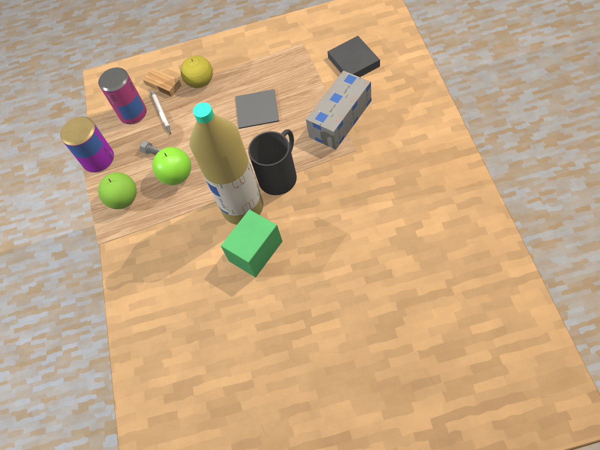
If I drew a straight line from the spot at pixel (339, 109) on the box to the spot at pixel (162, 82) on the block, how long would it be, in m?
0.442 meters

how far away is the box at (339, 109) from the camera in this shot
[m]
1.235 meters

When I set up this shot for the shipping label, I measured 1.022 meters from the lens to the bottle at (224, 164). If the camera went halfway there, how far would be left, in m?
0.511 meters

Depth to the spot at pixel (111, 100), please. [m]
1.295 meters

